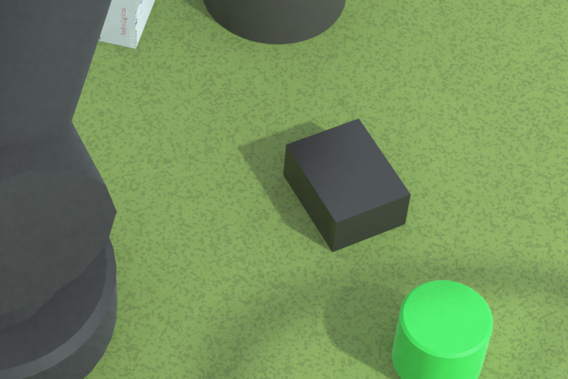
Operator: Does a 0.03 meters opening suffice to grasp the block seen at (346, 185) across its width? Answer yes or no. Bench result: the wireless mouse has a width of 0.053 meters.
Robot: no
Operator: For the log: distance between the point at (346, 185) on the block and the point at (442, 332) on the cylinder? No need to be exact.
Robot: 0.1 meters
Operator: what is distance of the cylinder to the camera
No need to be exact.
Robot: 0.75 meters
